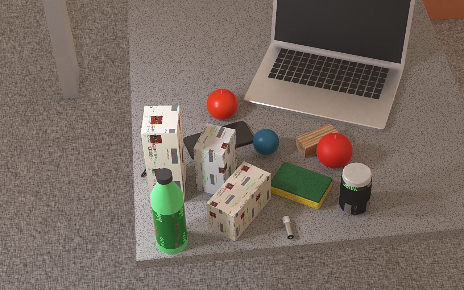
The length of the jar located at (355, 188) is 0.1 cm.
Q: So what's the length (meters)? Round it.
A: I think there's been a mix-up: it looks like 0.1 m, not 0.1 cm.
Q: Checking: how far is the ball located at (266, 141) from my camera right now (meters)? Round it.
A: 1.9 m
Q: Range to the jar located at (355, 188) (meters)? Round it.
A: 1.8 m
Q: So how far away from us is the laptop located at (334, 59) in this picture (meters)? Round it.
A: 2.2 m
